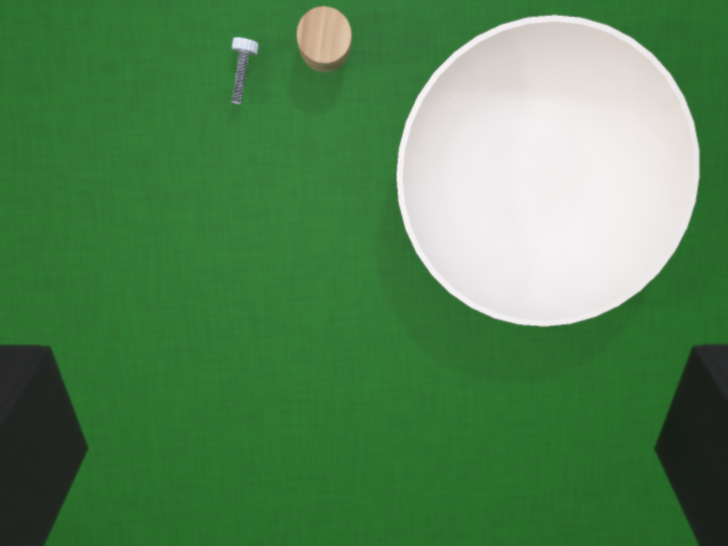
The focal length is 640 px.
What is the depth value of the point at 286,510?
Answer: about 16.2 inches
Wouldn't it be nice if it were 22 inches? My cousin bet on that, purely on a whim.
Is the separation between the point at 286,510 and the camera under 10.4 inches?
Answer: no
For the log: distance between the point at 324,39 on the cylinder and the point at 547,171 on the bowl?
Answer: about 6 inches
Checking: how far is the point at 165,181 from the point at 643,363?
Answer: about 12.6 inches
